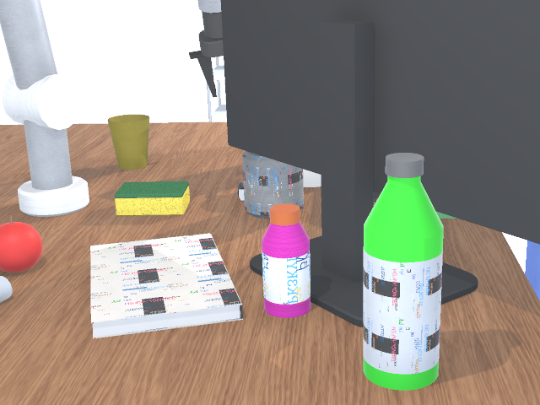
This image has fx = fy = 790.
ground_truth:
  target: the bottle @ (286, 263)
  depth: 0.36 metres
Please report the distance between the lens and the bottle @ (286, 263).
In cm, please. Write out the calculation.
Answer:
Distance from the camera = 36.0 cm (your figure)
No estimate is needed, so the answer is 36.0 cm.
